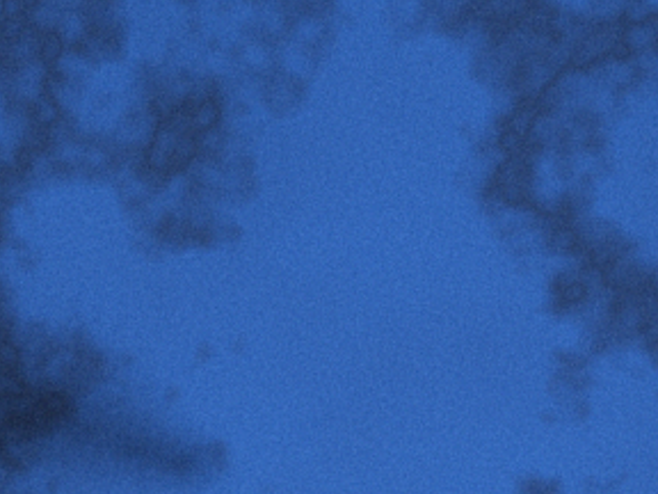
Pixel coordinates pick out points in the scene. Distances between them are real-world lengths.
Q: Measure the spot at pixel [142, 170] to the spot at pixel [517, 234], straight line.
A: Estimated: 8.2 cm.
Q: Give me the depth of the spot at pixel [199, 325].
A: It's roughly 20.7 cm from the lens.
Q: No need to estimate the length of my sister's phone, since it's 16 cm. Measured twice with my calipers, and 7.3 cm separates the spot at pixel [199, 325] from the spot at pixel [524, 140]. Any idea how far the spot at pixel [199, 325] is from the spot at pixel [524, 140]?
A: Straight line: 7.3 cm.
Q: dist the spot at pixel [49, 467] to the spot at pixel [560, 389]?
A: 10.9 cm
